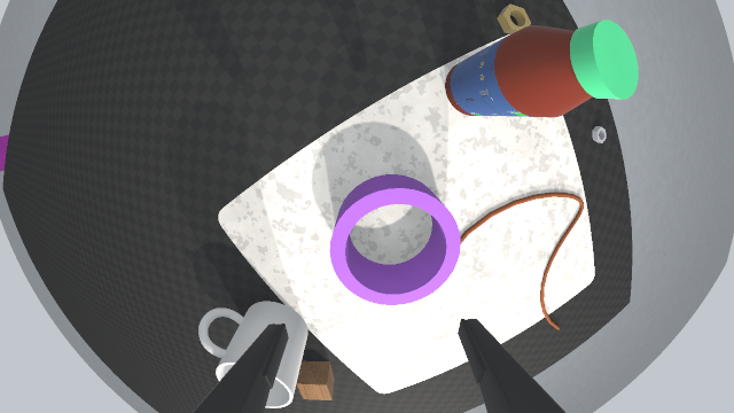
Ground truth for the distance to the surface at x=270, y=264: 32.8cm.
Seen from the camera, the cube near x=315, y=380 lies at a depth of 34.9cm.
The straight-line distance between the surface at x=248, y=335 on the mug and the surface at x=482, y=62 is 36.9cm.
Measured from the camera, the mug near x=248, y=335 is 27.9cm away.
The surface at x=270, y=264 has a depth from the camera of 32.8cm.
